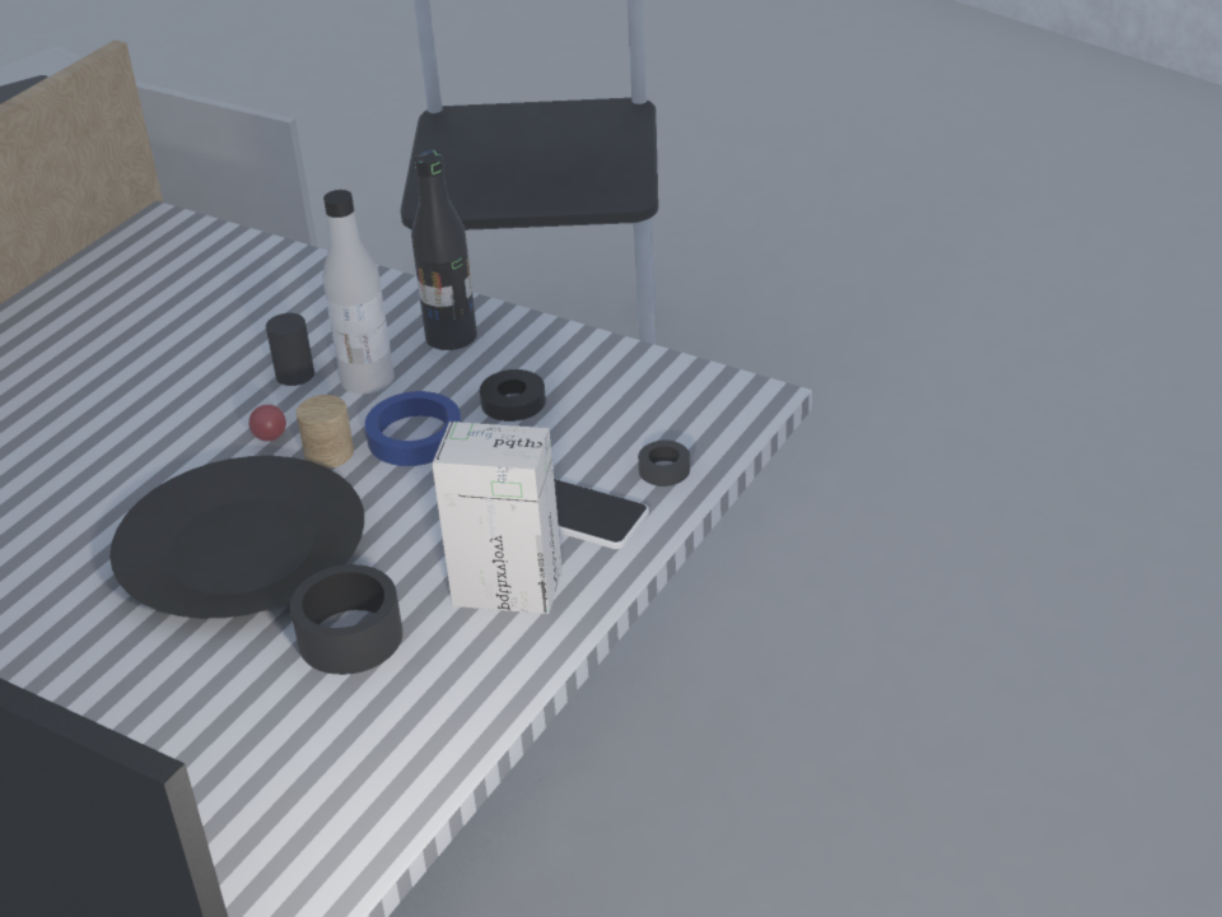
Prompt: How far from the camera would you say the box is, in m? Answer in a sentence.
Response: The box is at a depth of 1.66 m.

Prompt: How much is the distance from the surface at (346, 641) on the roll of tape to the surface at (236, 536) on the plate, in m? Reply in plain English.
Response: Straight-line distance, the surface at (346, 641) on the roll of tape to the surface at (236, 536) on the plate: 0.25 m.

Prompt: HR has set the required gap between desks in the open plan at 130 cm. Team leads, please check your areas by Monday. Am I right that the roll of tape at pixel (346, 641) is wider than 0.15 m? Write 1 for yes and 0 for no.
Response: 0

